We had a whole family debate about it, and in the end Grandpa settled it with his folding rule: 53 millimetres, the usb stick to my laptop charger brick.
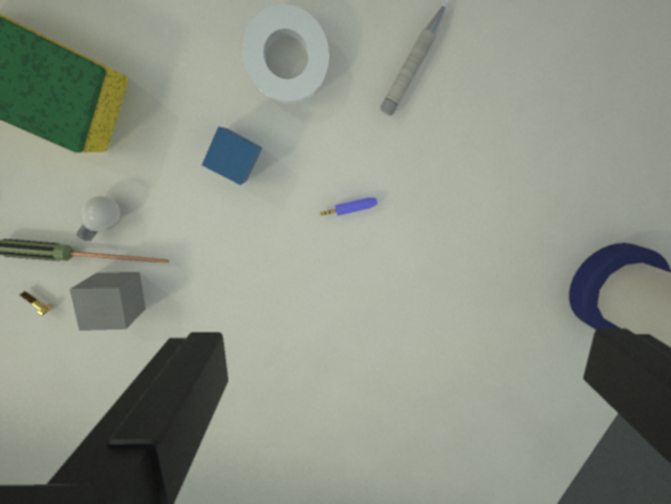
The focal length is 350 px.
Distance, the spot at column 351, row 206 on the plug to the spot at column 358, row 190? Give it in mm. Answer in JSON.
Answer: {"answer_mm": 17}
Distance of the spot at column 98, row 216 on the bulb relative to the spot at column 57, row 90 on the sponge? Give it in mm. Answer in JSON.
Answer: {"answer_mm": 86}
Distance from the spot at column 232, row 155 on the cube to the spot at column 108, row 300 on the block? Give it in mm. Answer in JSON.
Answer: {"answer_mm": 149}
